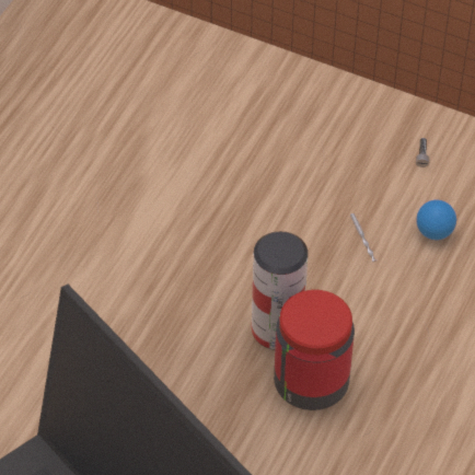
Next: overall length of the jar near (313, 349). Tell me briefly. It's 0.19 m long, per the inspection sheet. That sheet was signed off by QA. 0.19 m.
